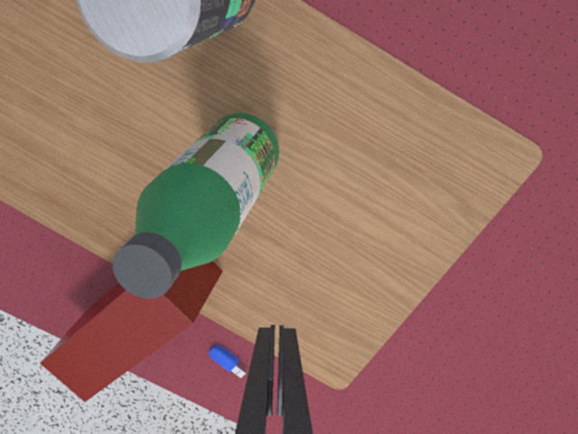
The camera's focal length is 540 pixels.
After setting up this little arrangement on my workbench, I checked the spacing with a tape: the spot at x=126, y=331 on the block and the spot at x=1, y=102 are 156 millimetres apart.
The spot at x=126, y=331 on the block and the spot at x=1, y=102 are 156 millimetres apart.
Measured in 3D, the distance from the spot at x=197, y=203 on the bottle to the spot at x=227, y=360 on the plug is 191 millimetres.
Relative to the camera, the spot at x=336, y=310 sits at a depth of 344 millimetres.
